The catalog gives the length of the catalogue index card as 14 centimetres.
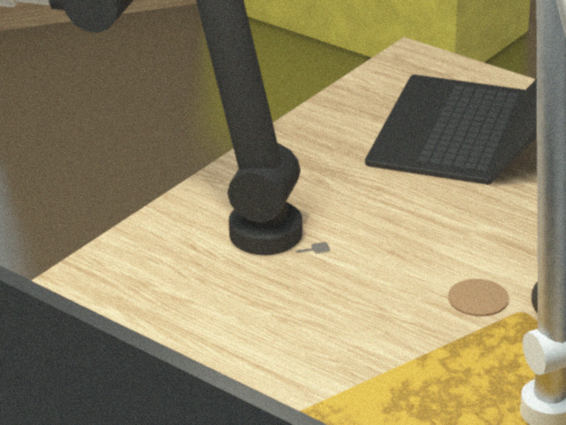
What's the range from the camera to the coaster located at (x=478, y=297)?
225 centimetres
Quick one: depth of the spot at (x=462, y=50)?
405 centimetres
